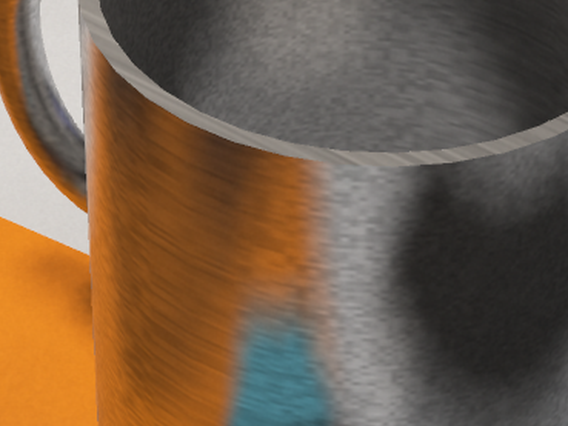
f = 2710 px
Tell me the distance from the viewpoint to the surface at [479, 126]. Maybe 47.3 centimetres.
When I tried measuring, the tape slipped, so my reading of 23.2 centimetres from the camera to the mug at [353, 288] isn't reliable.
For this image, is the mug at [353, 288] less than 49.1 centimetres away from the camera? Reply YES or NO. YES
